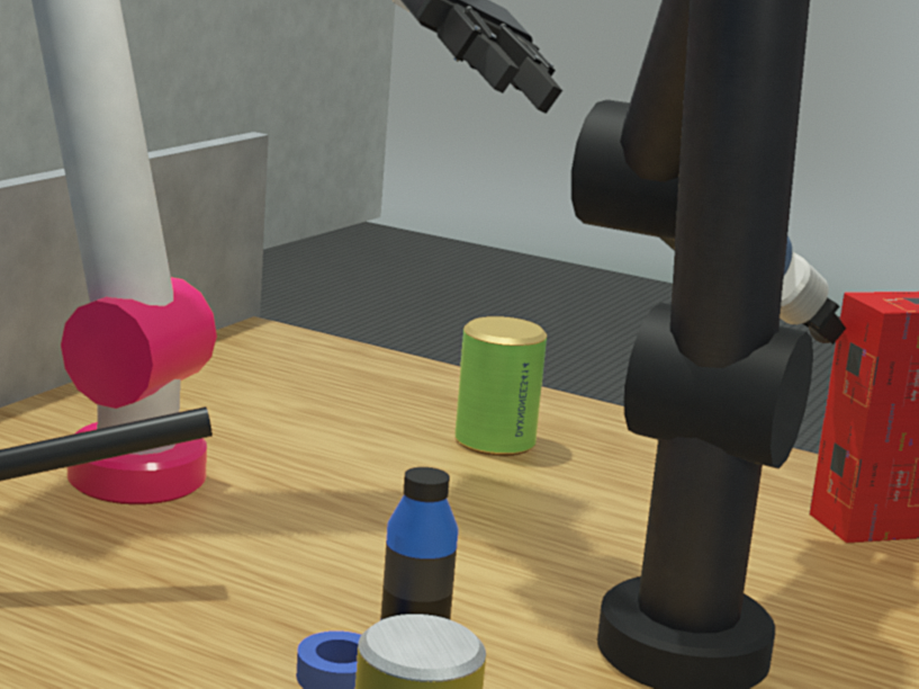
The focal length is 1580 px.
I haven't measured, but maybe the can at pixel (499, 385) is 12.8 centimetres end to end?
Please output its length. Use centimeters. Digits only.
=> 12.4
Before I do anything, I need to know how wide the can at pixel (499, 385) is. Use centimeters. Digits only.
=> 7.3
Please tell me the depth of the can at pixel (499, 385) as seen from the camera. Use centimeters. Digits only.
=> 138.7
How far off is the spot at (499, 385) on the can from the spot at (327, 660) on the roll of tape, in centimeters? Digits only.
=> 42
